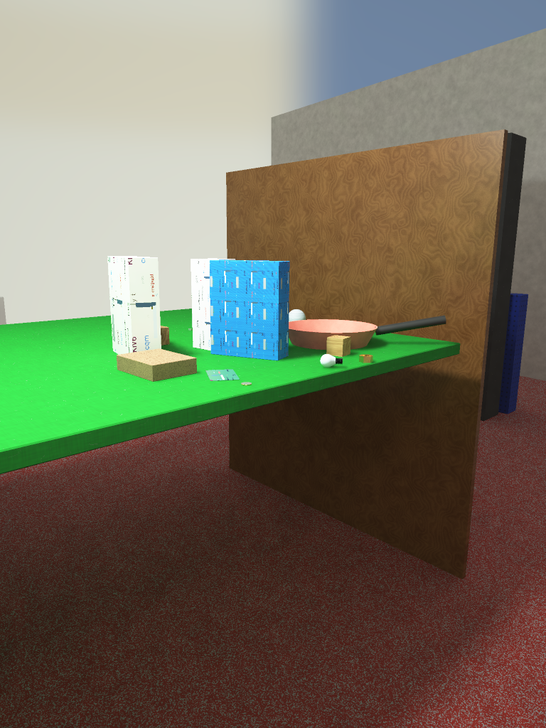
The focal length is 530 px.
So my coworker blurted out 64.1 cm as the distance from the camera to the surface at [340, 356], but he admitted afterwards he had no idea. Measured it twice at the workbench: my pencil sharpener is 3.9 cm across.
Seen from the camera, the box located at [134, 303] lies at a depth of 106.6 cm.
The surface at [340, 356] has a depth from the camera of 118.1 cm.
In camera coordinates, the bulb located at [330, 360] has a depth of 105.7 cm.
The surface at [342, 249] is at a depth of 174.9 cm.
